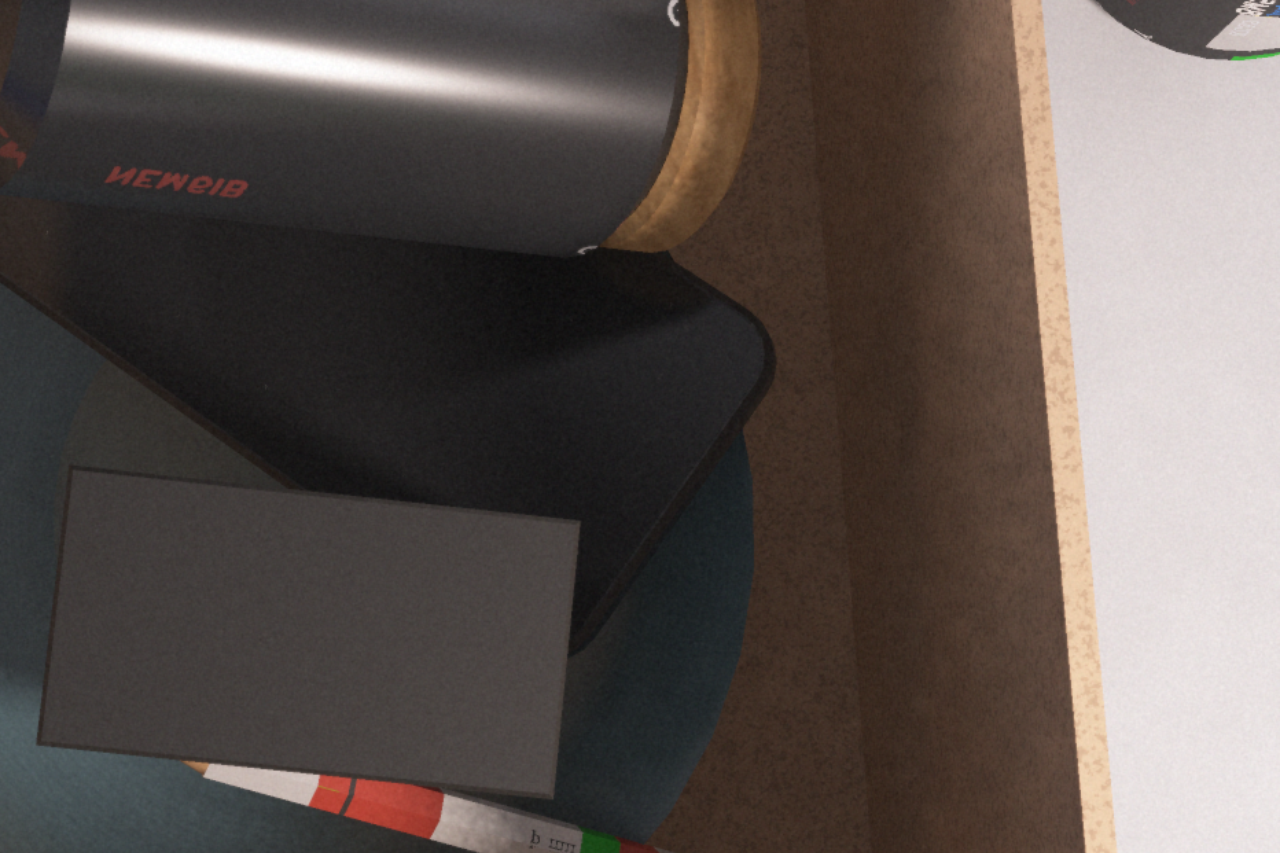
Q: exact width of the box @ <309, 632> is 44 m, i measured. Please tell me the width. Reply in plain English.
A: 44 m can't be right. It looks like about 44 mm.
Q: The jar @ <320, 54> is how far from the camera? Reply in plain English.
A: Approximately 498 mm.
